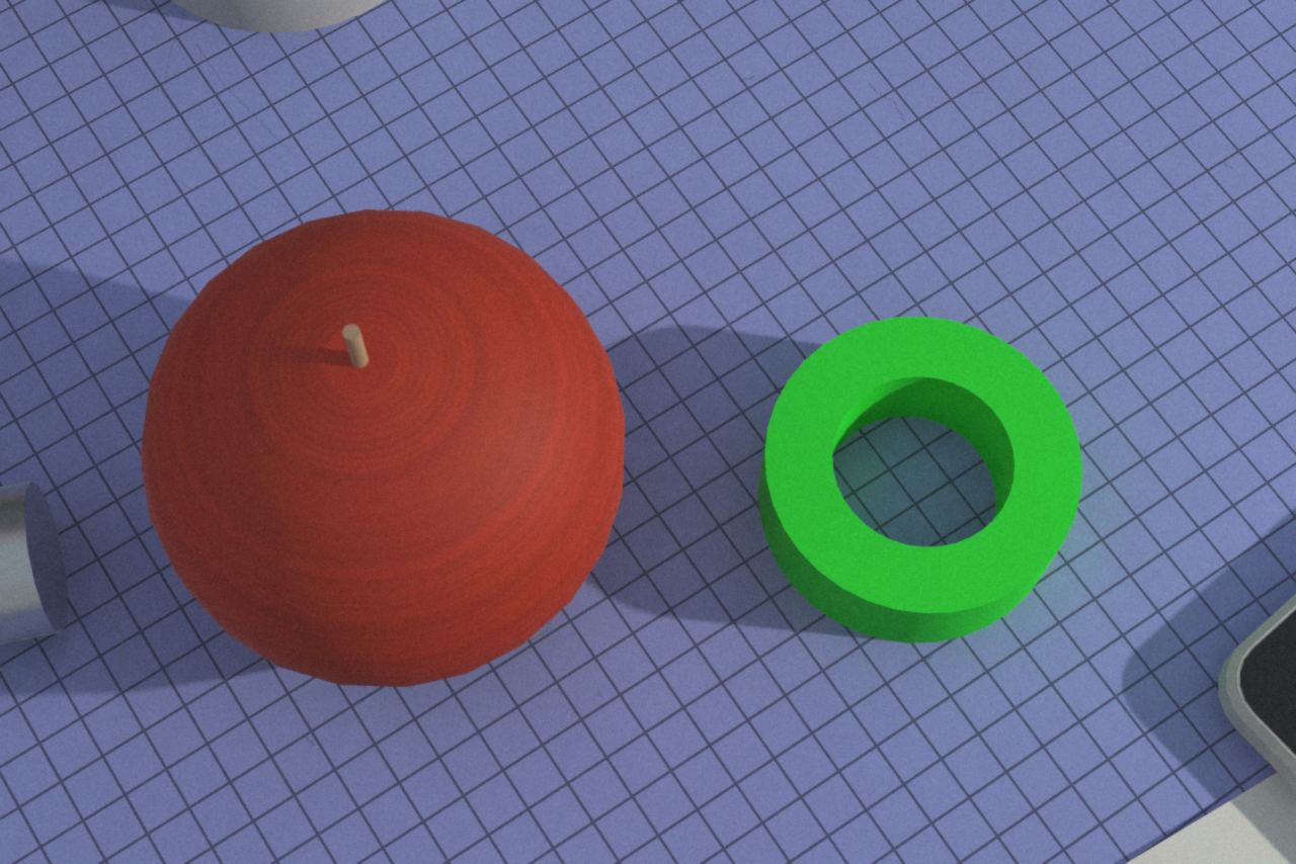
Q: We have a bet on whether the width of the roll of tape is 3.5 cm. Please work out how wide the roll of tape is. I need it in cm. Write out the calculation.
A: Depth ≈ 35.0 cm
Edge pixels: (773, 408), (1058, 550)
Span in pixels = √((1058 − 773)² + (550 − 408)²) = 318 px
Focal length ≈ 2000 px
Actual span = depth × span in pixels / focal length = 35.0 × 318 / 2000 = 5.6 cm
